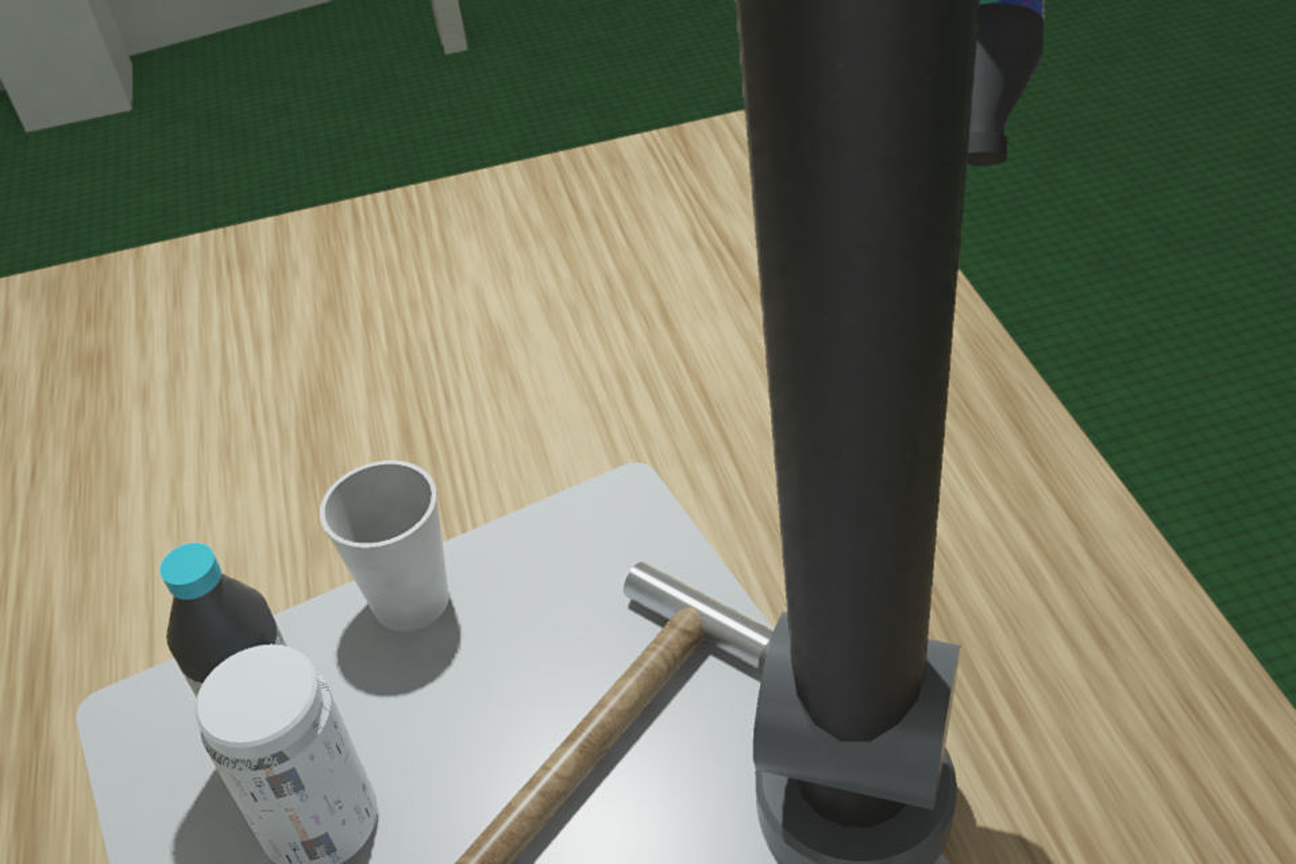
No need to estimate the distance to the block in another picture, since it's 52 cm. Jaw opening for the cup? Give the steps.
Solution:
Distance from the camera ≈ 85.1 cm
Edges: (350, 571), (438, 519)
Size in pixels = √((438 - 350)² + (571 - 519)²) = 102 px
Focal length ≈ 1320 px
True size = distance from the camera × size in pixels / focal length = 85.1 × 102 / 1320 = 6.6 cm
